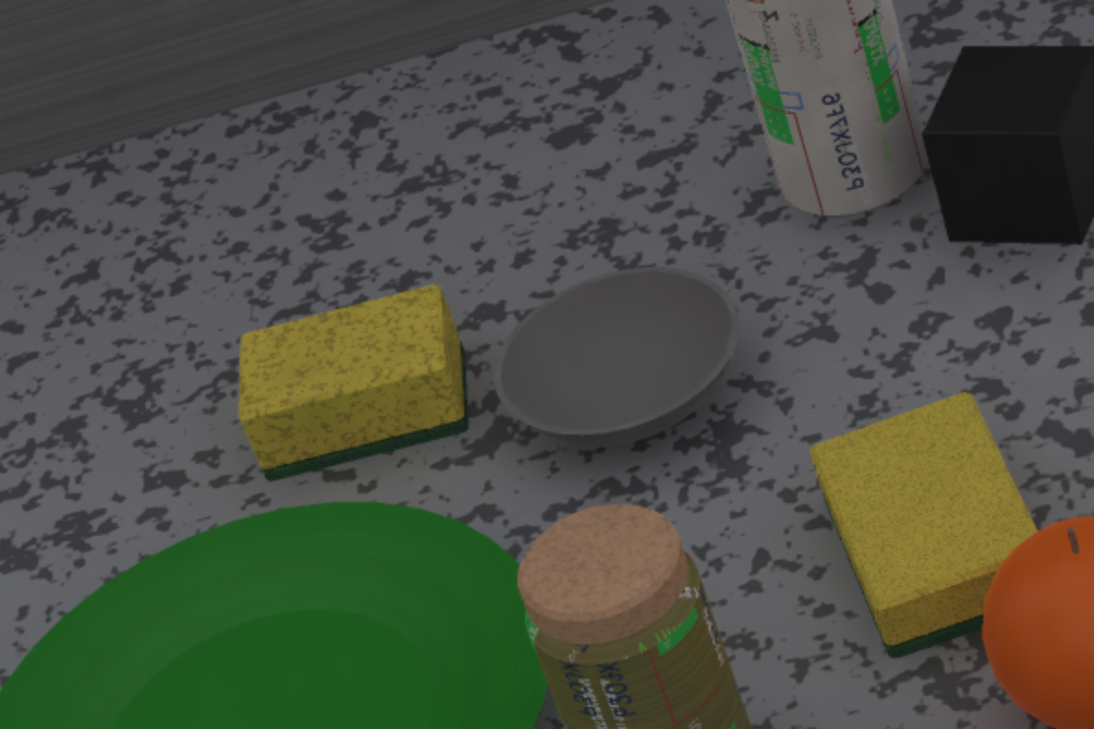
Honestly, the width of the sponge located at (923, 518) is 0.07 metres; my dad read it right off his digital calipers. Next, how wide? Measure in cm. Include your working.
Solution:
Real size = 7.0 cm (given)
No estimate is needed, so the answer is 7.0 cm.
